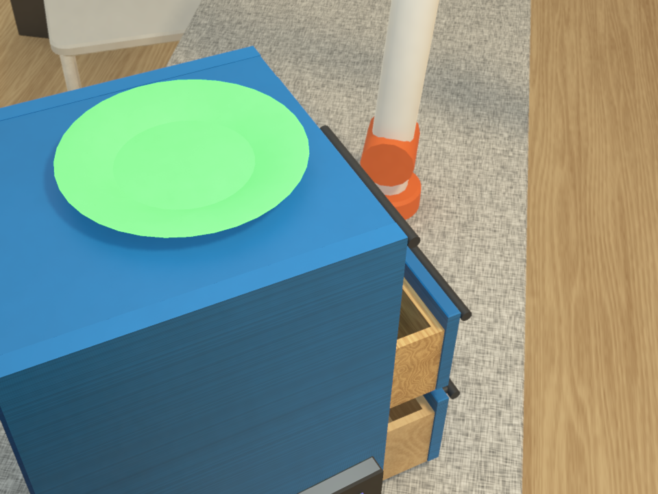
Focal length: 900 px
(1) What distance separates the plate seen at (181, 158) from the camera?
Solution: 25.3 inches.
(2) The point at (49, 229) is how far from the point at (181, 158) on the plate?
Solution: 4.2 inches.
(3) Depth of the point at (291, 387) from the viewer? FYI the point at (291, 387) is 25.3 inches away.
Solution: 25.3 inches.
